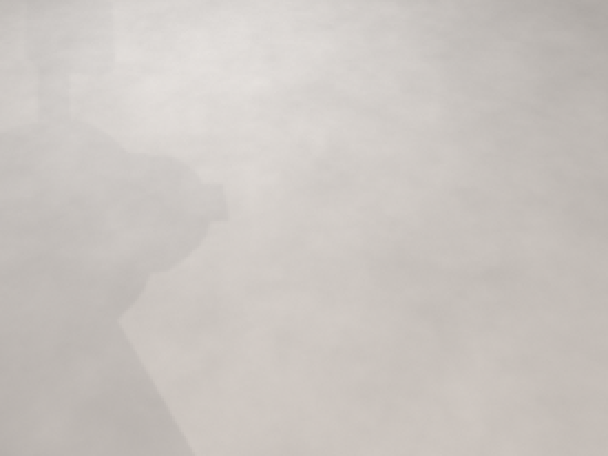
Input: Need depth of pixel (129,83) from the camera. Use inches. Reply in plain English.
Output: The distance from the camera to pixel (129,83) is 26.1 inches.
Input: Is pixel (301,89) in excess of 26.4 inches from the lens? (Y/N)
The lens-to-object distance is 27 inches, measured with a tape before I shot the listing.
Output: Y.
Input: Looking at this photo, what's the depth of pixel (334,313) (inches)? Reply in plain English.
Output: The scene depth at pixel (334,313) is 18.8 inches.
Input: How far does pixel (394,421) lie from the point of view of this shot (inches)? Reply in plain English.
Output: Seen from the camera, pixel (394,421) lies at a depth of 16.4 inches.
